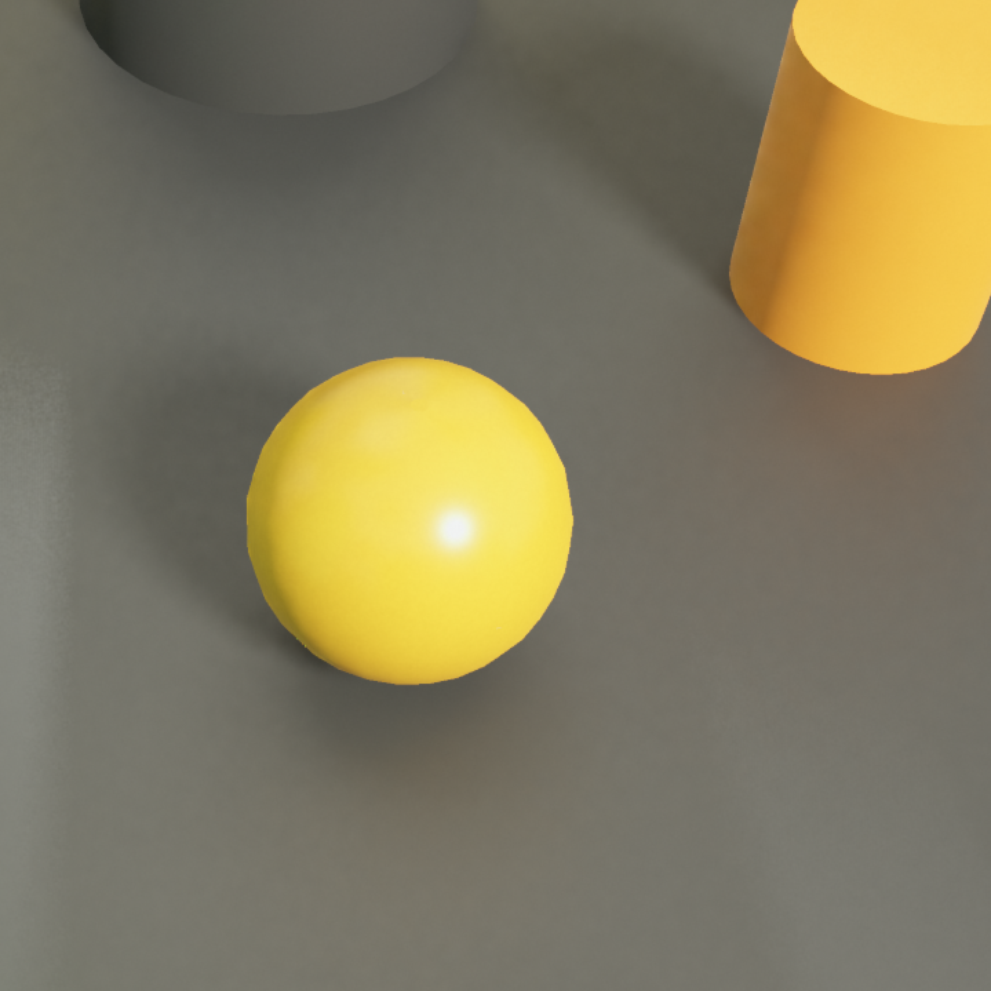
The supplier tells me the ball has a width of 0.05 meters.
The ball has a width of 0.05 meters.
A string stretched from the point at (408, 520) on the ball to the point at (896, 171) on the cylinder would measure 0.12 meters.
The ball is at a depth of 0.28 meters.
